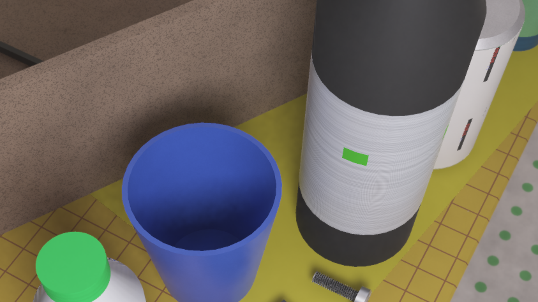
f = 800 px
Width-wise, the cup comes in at 0.081 m.
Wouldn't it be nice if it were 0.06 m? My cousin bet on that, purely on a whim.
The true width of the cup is 0.081 m.
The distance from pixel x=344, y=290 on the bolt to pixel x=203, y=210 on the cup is 0.099 m.
